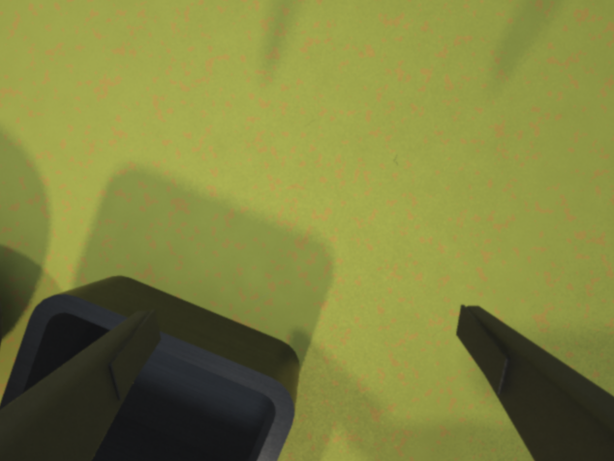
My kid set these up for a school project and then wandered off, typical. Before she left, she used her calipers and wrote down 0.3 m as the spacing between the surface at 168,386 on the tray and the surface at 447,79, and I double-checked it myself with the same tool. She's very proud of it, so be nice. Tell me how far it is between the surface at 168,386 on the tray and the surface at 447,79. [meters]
0.3 m
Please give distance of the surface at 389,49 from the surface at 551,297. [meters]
0.209 m
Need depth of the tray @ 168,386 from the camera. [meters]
0.236 m
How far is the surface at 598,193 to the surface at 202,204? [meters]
0.279 m
